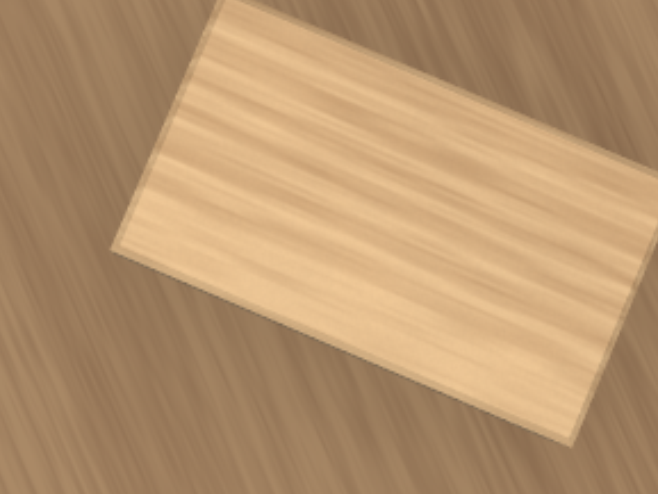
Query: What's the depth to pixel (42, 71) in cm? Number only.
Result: 48.2
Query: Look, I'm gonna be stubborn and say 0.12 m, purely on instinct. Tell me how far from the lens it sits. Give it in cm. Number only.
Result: 48.2
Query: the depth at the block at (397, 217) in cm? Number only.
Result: 45.2
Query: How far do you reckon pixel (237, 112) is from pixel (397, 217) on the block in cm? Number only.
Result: 3.5
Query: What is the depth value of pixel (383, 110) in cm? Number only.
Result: 45.2
